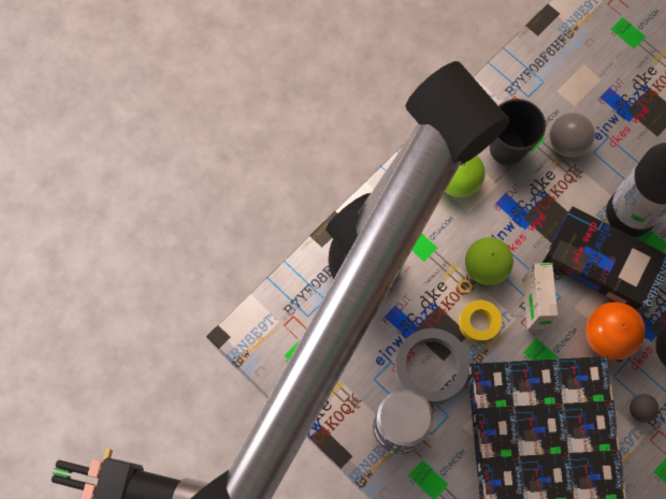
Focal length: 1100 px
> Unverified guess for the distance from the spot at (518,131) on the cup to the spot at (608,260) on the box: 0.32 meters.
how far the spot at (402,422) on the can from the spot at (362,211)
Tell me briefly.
Straight line: 0.28 meters.
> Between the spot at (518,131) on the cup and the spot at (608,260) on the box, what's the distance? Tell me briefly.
Roughly 0.24 meters in a straight line.
